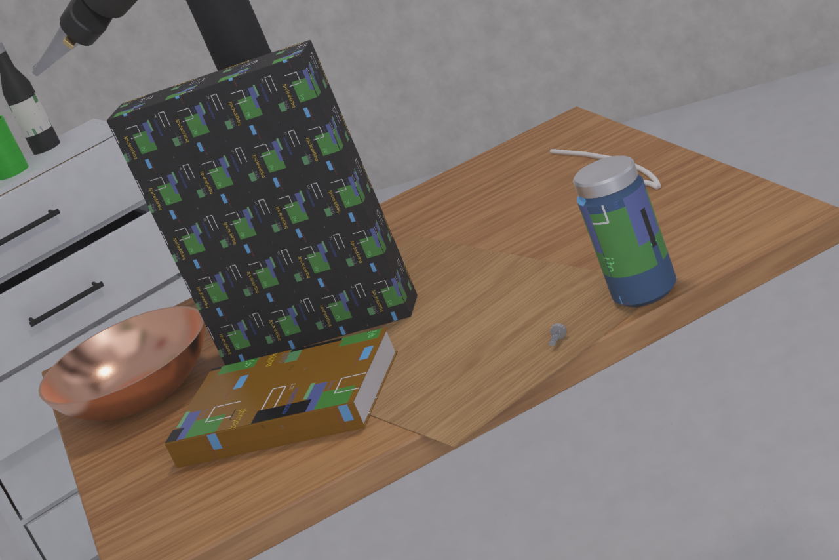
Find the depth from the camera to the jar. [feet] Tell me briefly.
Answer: Close to 4.3 ft.
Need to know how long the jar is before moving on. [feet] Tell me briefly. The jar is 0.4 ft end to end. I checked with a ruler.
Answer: 0.4 ft end to end.
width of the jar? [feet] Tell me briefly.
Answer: 0.2 ft wide.
